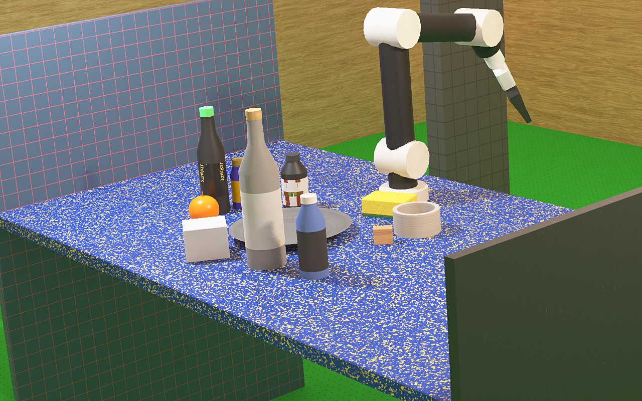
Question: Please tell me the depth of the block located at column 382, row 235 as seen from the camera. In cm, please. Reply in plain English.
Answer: The distance between the lens and the block located at column 382, row 235 is 265 cm.

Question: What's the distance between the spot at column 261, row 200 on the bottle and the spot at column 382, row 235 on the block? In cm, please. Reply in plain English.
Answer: The direct distance between the spot at column 261, row 200 on the bottle and the spot at column 382, row 235 on the block works out to 27 cm.

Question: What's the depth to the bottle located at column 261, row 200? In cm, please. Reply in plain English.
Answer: The range from the camera to the bottle located at column 261, row 200 is 252 cm.

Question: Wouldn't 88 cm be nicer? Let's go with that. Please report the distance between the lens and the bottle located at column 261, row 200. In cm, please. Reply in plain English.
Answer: Relative to the camera, the bottle located at column 261, row 200 sits at a depth of 252 cm.

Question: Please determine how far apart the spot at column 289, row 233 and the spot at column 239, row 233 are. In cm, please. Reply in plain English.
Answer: The spot at column 289, row 233 and the spot at column 239, row 233 are 10 cm apart.

